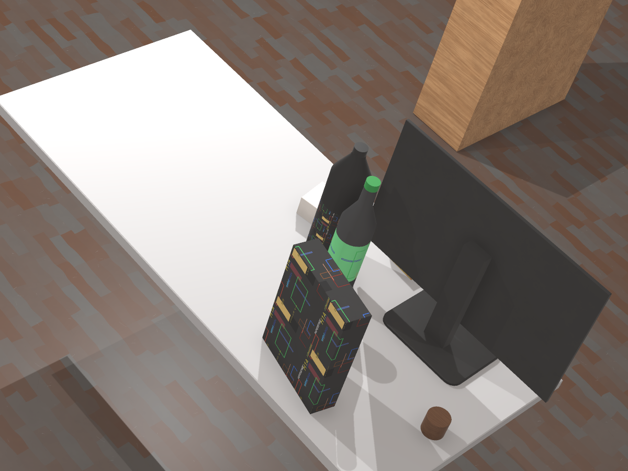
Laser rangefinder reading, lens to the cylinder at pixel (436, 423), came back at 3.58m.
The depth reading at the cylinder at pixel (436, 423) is 3.58m.
